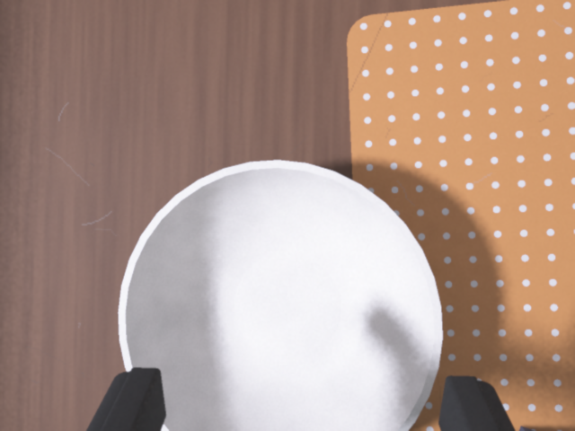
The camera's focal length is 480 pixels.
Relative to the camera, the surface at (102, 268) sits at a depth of 246 mm.
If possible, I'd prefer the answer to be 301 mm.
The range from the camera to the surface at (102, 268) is 246 mm.
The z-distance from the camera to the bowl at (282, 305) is 225 mm.
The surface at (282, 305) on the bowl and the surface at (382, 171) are 79 mm apart.
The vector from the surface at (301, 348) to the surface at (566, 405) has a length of 119 mm.
